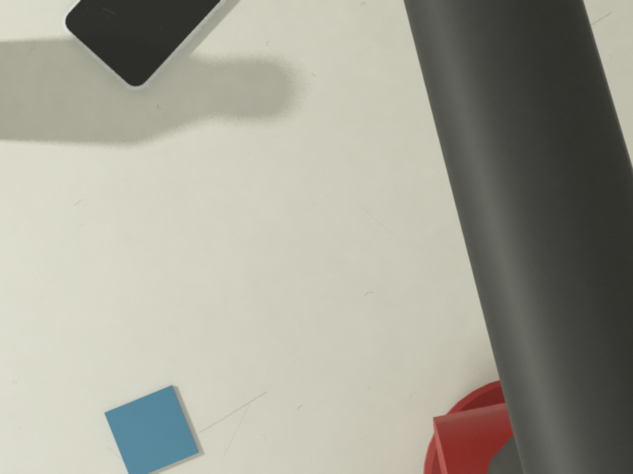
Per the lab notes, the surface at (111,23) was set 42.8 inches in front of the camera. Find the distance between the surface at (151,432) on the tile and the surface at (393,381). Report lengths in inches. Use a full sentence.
The 3D distance between the surface at (151,432) on the tile and the surface at (393,381) comes to 4.4 inches.

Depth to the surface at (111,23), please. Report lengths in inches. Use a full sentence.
The camera sees the surface at (111,23) at a depth of 42.8 inches.

